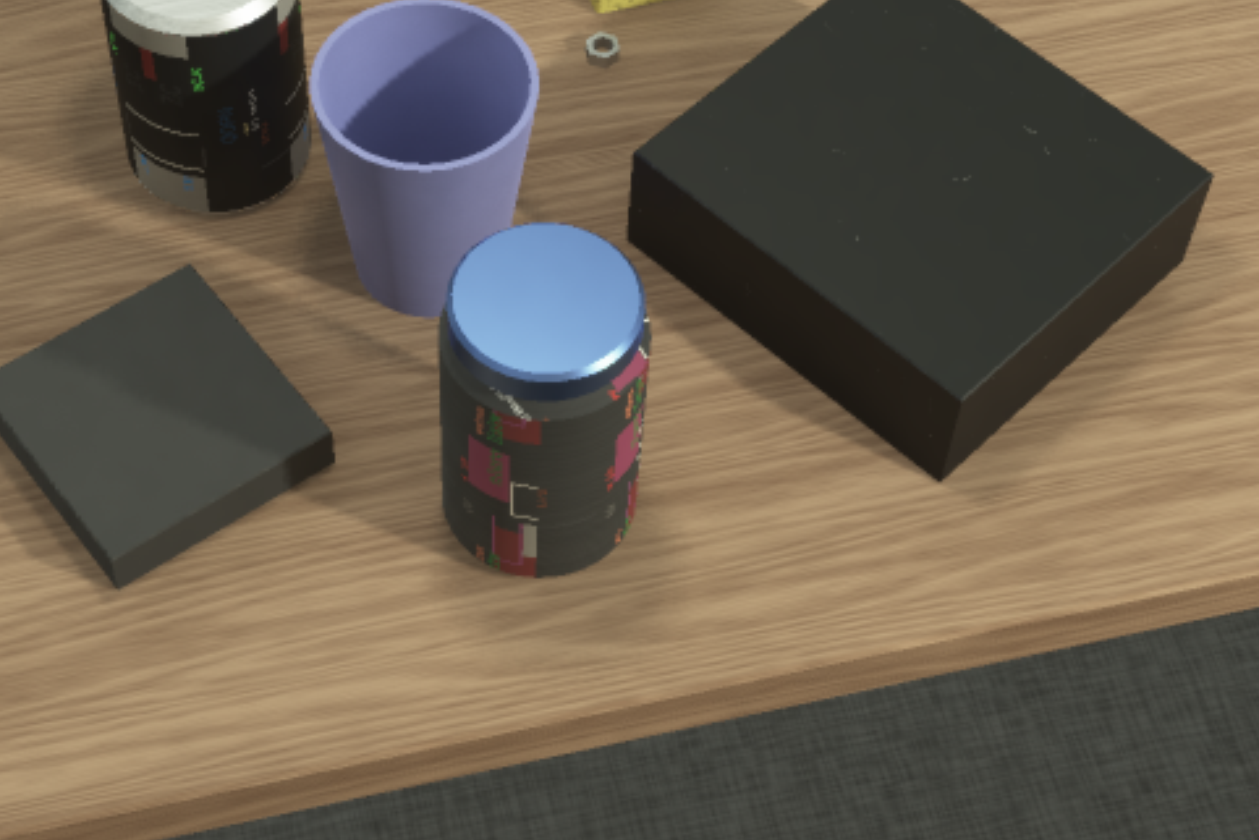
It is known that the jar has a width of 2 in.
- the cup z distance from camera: 29 in
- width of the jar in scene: 2 in
